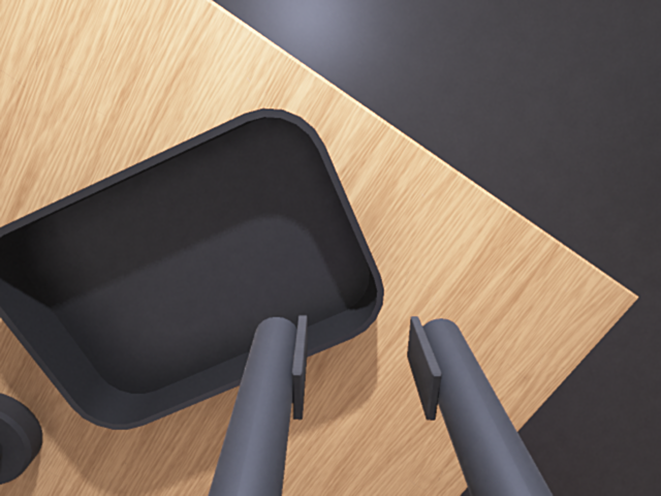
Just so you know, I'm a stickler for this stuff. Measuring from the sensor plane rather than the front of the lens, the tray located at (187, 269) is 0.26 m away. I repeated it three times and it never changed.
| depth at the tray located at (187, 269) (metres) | 0.26 |
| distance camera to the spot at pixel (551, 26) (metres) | 0.91 |
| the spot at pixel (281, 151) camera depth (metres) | 0.241 |
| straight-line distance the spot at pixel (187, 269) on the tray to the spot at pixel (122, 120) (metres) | 0.094 |
